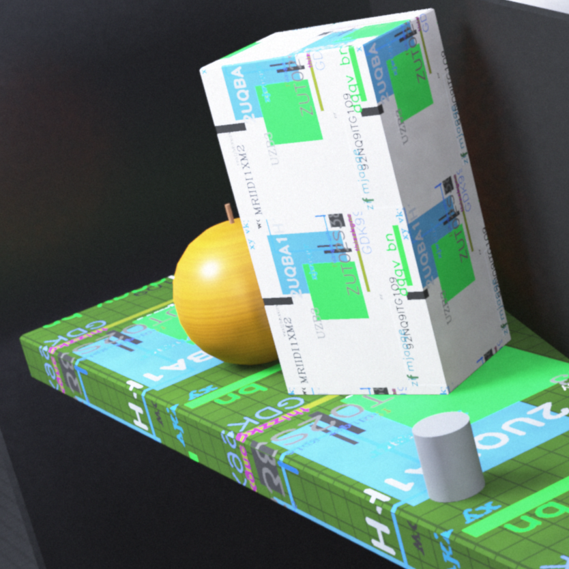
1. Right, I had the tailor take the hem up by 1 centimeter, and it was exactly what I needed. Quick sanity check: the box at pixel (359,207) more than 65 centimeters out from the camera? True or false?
True
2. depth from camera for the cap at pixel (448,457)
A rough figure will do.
68 centimeters
